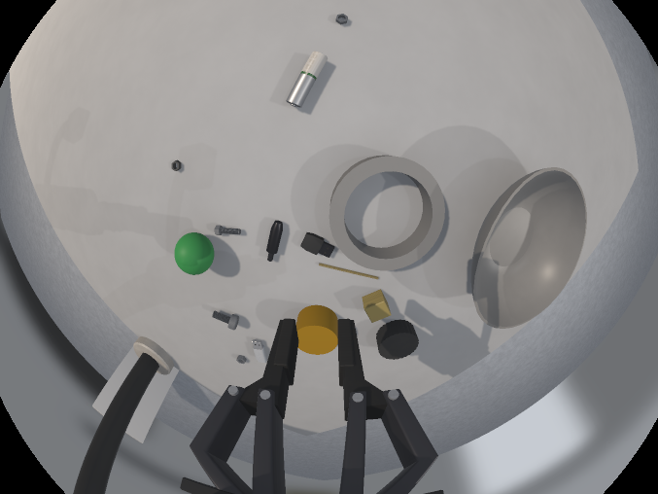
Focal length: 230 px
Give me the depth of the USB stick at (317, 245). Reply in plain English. It's about 8.3 in away.
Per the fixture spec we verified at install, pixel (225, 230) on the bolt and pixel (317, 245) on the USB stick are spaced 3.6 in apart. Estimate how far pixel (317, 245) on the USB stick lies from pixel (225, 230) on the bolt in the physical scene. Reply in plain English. It comes to 3.6 in.
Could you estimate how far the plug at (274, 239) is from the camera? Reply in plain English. That's 8.2 in.
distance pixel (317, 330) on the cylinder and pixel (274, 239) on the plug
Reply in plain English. I get 3.9 in.
